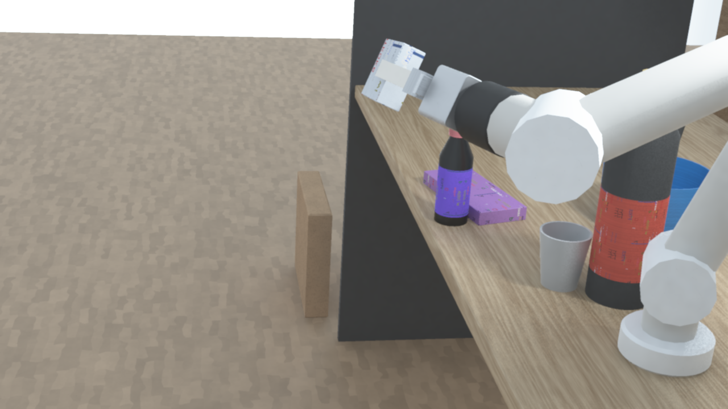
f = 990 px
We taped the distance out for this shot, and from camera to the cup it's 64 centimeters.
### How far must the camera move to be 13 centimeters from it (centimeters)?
51 centimeters

